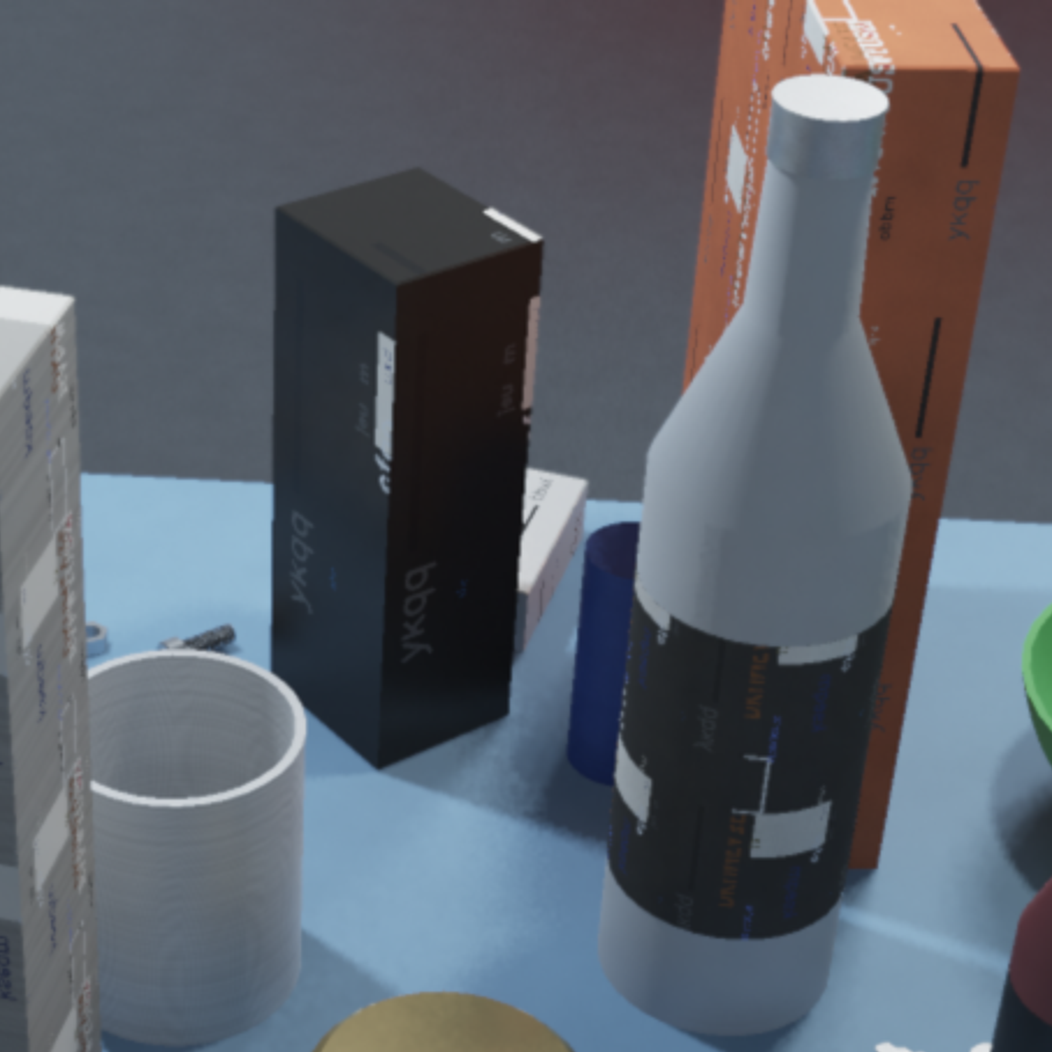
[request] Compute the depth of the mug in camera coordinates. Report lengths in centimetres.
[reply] 75.9 cm
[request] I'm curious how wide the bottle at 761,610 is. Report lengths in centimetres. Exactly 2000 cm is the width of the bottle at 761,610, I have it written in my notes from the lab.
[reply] That 2000 cm doesn't fit this picture. I'd estimate 7.4 cm.
